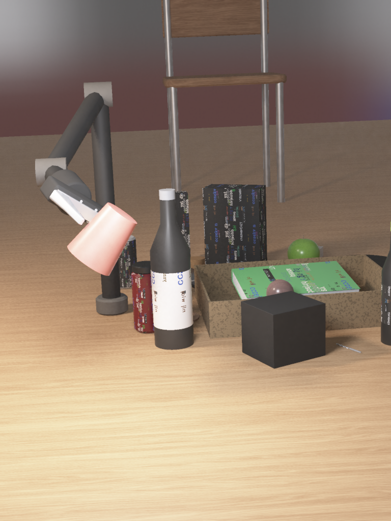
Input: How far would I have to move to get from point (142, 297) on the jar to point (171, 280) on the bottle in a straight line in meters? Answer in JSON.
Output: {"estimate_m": 0.13}
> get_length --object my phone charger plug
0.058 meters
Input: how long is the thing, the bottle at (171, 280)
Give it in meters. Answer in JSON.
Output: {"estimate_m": 0.31}
